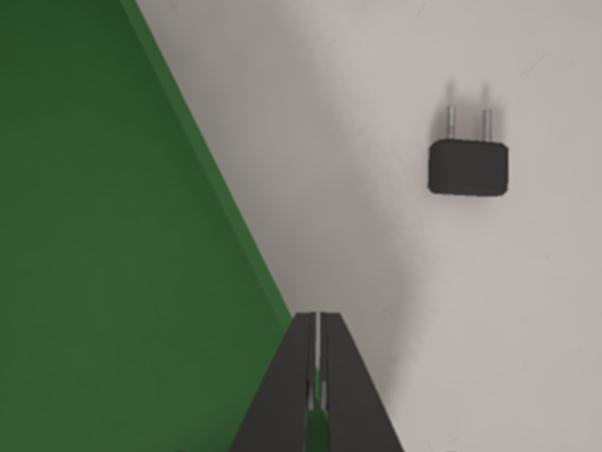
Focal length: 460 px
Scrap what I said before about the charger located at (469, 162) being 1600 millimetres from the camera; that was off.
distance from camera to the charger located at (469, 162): 204 millimetres.
